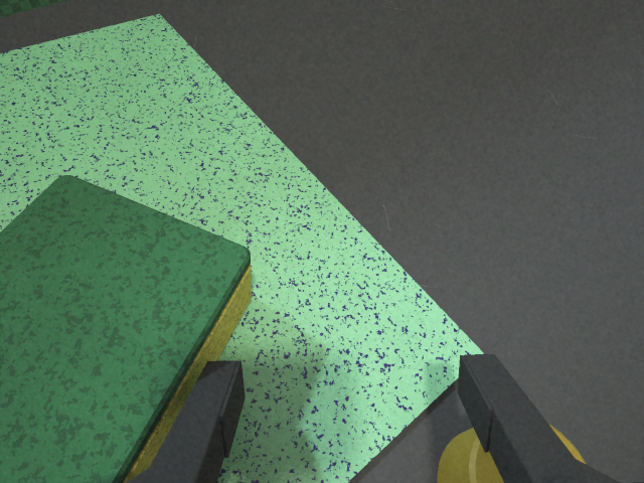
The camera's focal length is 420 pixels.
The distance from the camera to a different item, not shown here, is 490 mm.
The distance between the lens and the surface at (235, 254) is 137 mm.
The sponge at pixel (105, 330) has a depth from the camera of 118 mm.
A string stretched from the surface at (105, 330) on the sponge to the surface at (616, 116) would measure 310 mm.
